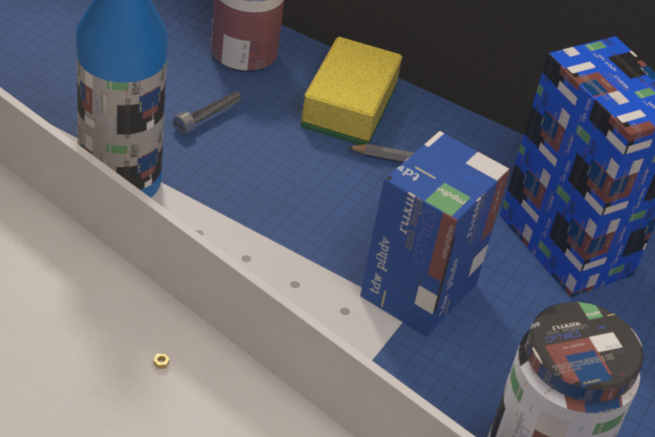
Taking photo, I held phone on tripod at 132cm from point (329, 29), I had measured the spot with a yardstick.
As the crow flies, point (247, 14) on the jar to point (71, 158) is 23.6cm.
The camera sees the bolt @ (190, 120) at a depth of 107.4cm.
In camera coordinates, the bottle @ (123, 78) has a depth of 92.8cm.
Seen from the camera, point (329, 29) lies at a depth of 132cm.
